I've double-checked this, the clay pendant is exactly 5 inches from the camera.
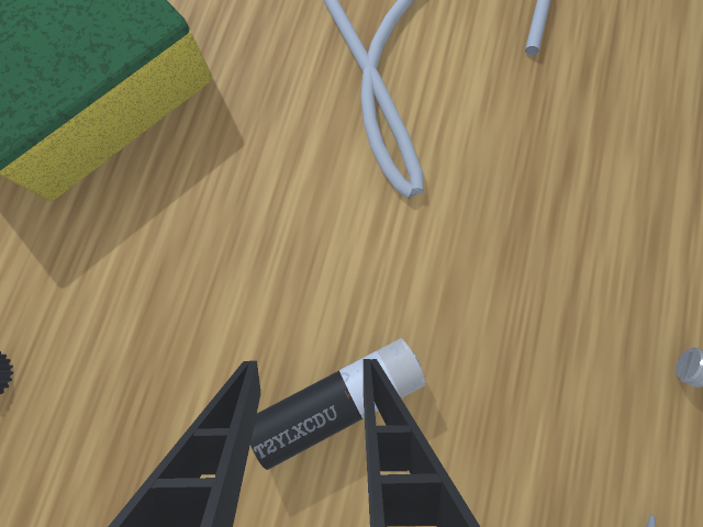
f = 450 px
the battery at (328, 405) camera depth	7 inches.
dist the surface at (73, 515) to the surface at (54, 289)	4 inches.
